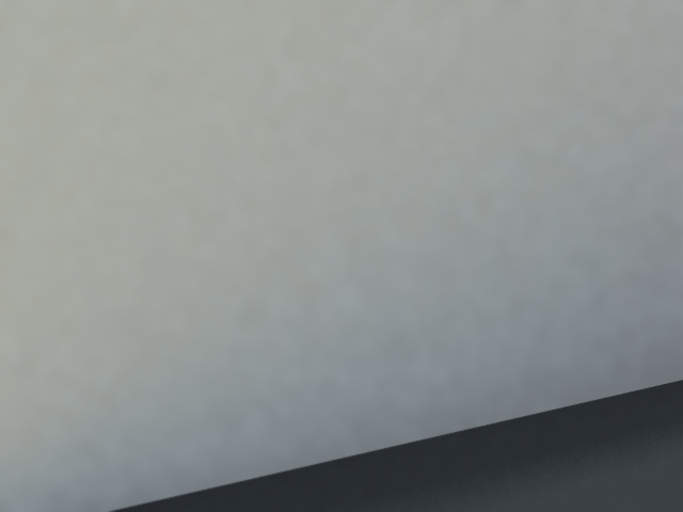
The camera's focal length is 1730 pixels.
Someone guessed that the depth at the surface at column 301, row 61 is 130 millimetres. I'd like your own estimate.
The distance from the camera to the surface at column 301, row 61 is 334 millimetres.
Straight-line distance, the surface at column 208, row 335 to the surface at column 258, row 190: 29 millimetres.
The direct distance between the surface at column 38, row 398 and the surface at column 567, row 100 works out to 159 millimetres.
